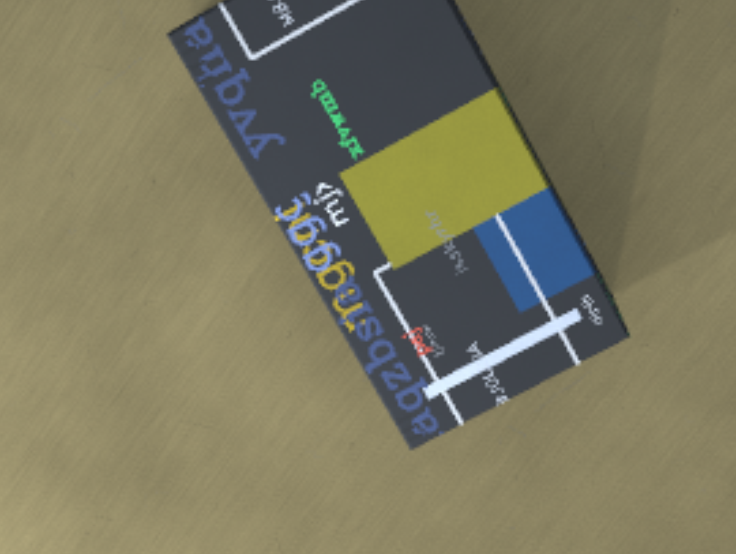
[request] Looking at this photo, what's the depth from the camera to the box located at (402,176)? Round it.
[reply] 40 centimetres
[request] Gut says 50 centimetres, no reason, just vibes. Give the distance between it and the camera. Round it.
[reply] 40 centimetres
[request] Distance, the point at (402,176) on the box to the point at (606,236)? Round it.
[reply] 8 centimetres
